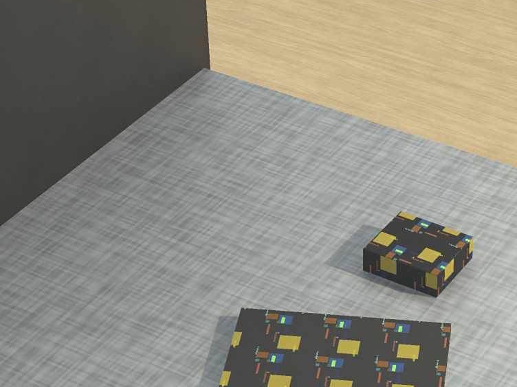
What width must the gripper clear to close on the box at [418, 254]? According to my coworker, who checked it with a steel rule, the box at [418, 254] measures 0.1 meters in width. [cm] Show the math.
Real size = 10.0 cm (given)
There's nothing to calculate: the width is 10.0 cm.
